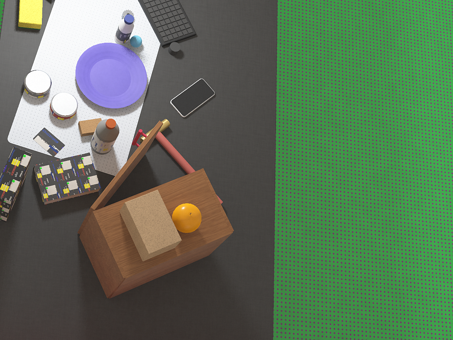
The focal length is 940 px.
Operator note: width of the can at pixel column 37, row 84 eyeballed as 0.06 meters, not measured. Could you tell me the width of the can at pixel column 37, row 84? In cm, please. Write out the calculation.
Depth ≈ 294.0 cm
Edge pixels: (24, 80), (50, 87)
Size in pixels = sqrt((50 - 24)^2 + (87 - 80)^2) = 27 px
Actual size = depth * size in pixels / focal length = 294.0 * 27 / 940 = 8.4 cm
